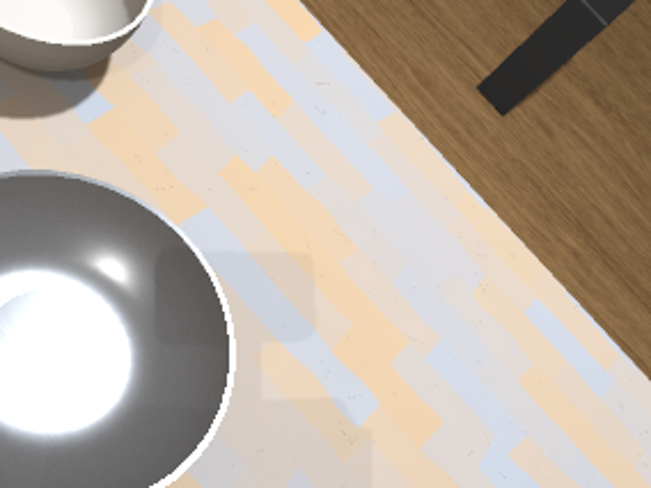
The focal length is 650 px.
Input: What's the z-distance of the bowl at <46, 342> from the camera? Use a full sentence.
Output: Along the camera's viewing axis, the bowl at <46, 342> is 31 cm out.
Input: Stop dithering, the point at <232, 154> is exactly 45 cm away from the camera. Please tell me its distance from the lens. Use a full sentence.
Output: The z-distance from the camera to the point at <232, 154> is 45 cm.
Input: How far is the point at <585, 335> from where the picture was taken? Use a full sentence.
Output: The camera sees the point at <585, 335> at a depth of 54 cm.
